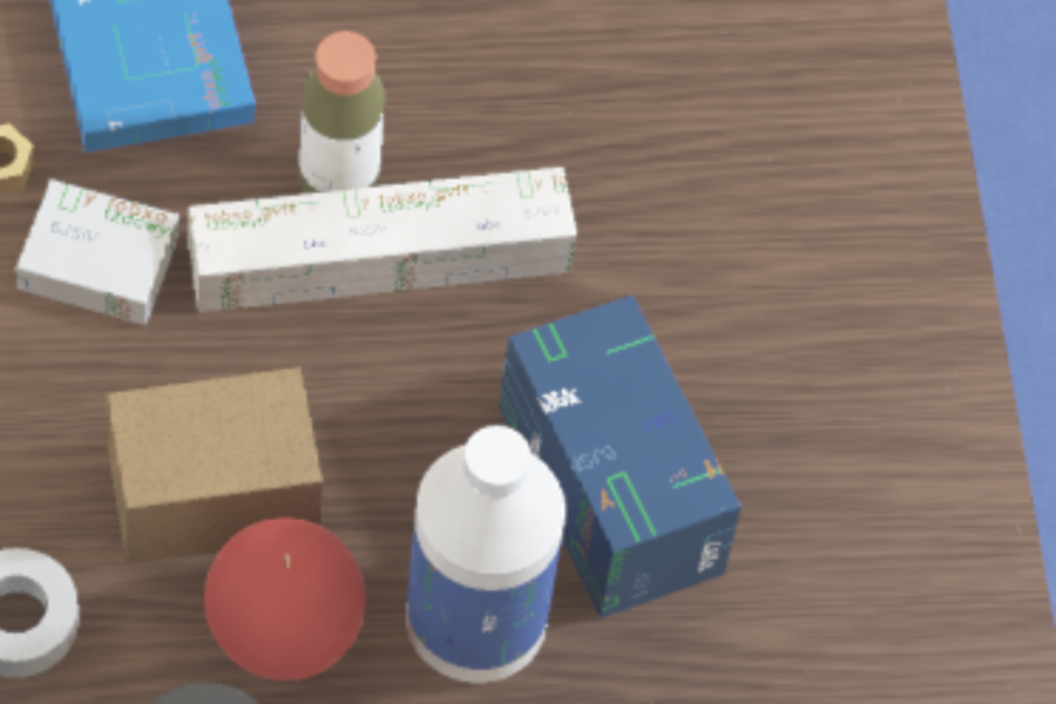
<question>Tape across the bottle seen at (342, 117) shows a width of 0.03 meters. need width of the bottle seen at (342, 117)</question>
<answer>0.03 meters</answer>
